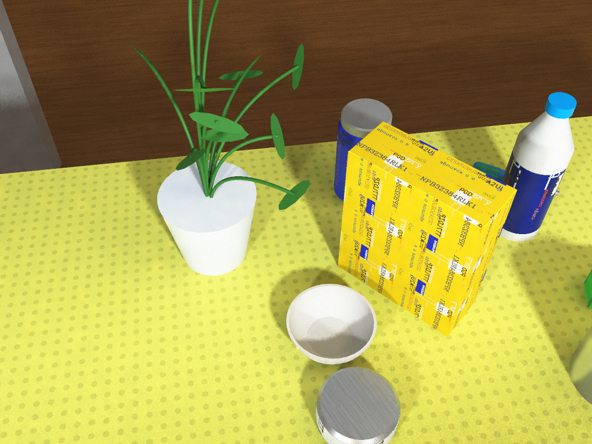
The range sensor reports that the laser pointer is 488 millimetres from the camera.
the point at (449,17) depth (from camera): 2743 millimetres
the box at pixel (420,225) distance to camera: 656 millimetres
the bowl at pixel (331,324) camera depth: 749 millimetres
